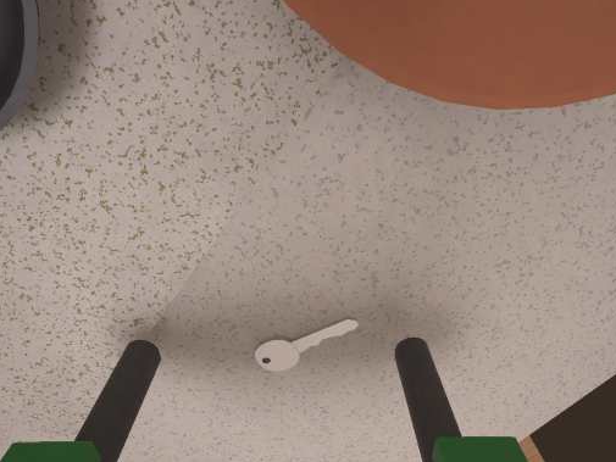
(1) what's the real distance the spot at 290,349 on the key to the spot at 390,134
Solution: 10.3 centimeters
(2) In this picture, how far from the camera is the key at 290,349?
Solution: 16.9 centimeters
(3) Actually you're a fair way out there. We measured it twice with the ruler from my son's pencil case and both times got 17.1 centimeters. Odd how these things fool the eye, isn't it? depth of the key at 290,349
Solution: 17.1 centimeters
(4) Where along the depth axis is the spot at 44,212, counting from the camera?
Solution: 13.4 centimeters
